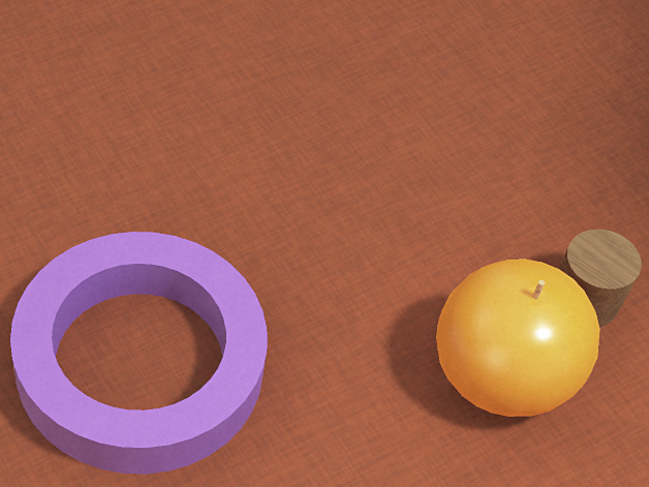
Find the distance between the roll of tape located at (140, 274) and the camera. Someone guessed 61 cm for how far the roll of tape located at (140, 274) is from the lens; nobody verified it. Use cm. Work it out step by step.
Actual size ≈ 11.0 cm
Endpoints: (11, 353), (266, 353)
Apparent size = 266 - 11 = 255 px
Focal length ≈ 1320 px
Depth = focal length × actual size / apparent size = 1320 × 11.0 / 255 = 56.9 cm
